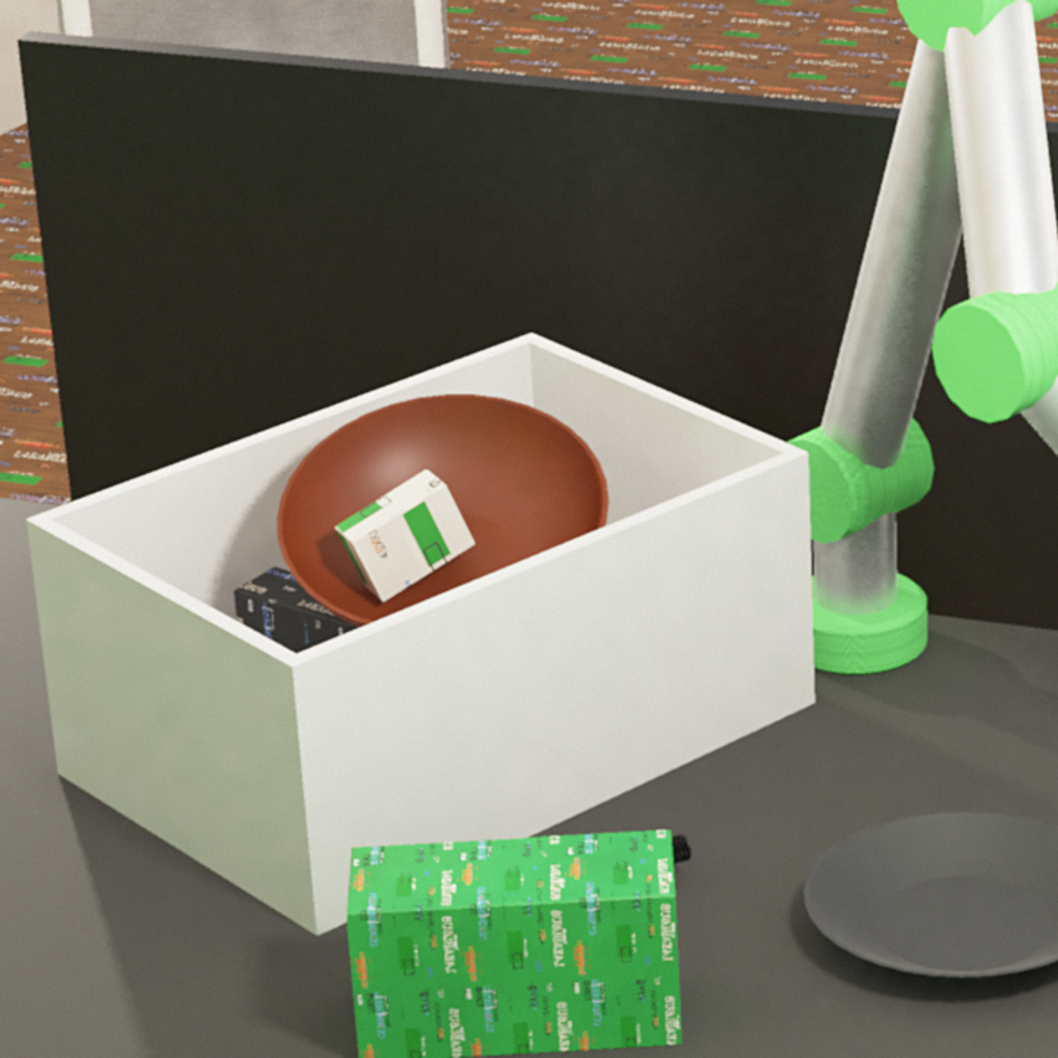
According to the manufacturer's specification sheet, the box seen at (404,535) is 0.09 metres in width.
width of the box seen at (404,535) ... 0.09 metres
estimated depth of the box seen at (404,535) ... 3.04 metres
